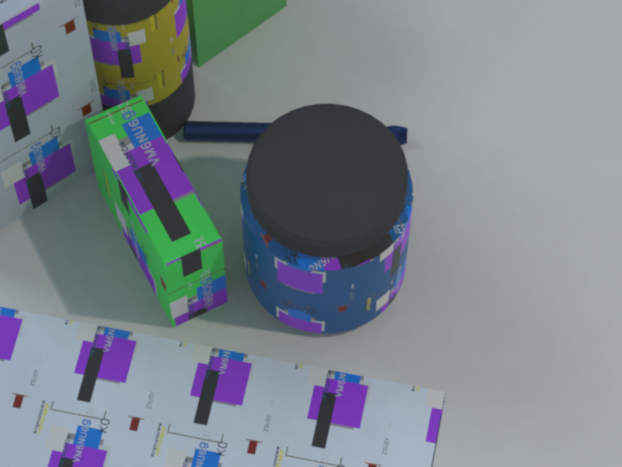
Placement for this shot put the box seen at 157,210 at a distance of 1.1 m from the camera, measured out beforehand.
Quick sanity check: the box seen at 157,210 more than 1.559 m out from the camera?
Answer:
No
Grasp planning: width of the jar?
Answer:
0.095 m
